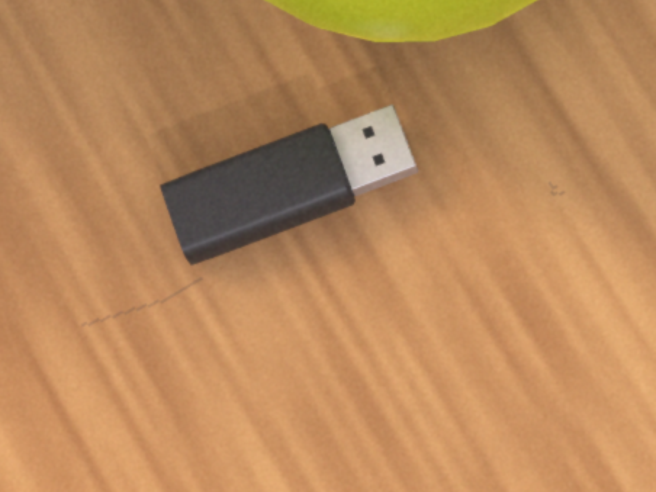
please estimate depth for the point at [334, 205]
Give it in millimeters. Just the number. 539
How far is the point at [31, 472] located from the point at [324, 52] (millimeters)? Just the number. 89
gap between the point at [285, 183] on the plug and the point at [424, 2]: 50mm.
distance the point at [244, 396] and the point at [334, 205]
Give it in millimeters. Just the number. 36
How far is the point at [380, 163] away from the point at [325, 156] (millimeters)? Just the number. 10
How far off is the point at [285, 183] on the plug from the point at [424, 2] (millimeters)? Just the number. 50
